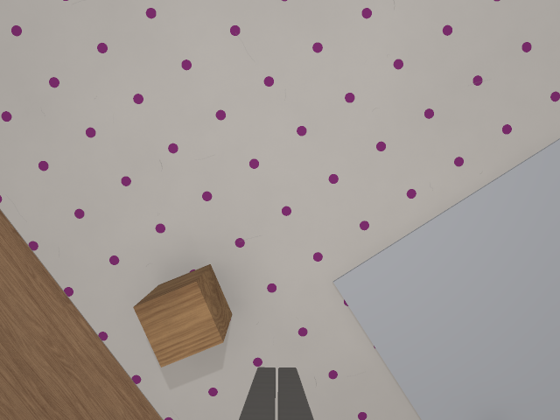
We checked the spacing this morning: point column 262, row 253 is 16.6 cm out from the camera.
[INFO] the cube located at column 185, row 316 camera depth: 13.7 cm
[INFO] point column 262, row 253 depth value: 16.6 cm
